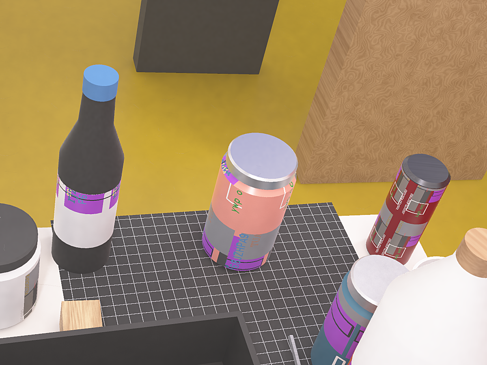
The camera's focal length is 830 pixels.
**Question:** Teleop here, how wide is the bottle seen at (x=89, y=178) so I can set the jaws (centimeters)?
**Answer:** 5.9 cm.

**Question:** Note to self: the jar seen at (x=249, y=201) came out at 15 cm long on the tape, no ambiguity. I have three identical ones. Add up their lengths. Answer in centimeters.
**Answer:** 45 cm.

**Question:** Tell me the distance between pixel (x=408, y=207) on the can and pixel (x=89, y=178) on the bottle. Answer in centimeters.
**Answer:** 34.1 cm.

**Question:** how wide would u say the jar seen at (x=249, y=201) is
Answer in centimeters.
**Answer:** 7.5 cm.

